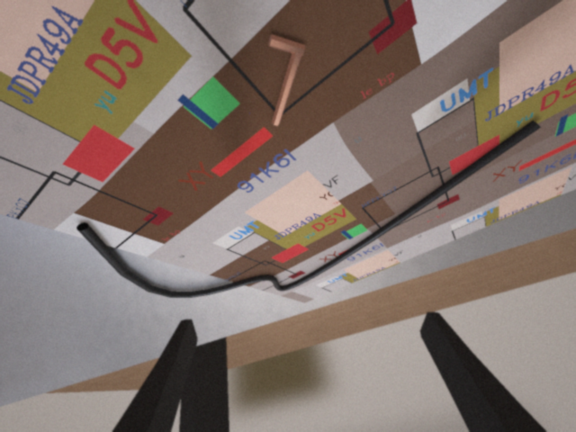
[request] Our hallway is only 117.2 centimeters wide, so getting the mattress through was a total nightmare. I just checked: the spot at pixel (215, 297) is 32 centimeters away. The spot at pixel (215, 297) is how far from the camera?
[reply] 32 centimeters
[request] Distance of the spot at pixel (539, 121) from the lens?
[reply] 17.7 centimeters
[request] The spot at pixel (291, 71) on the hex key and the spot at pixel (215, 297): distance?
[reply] 28.1 centimeters
